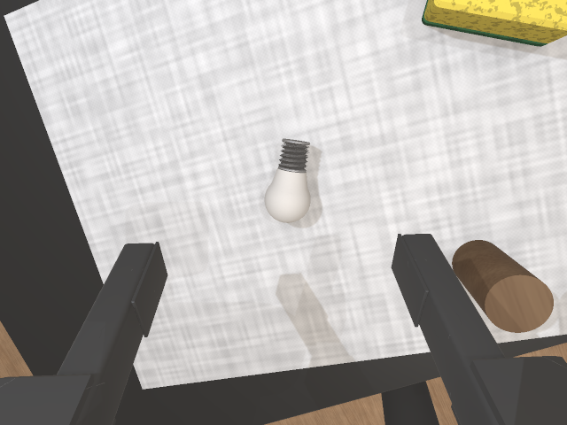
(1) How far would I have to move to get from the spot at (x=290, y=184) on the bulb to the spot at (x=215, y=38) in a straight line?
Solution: They're about 0.099 metres apart.
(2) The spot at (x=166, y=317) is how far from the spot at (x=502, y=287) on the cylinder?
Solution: It's about 0.213 metres.
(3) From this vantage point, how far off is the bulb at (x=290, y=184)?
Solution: About 0.201 metres.
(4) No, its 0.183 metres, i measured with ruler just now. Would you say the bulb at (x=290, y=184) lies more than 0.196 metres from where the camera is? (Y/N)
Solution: N.
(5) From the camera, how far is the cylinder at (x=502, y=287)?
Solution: It's 0.148 metres away.
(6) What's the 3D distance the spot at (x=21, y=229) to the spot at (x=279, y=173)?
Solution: It comes to 0.187 metres.
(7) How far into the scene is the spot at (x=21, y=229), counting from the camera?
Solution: That's 0.244 metres.
